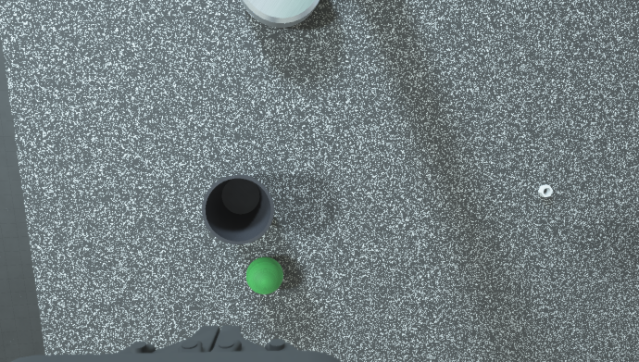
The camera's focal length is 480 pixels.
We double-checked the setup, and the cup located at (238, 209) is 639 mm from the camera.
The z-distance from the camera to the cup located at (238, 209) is 639 mm.
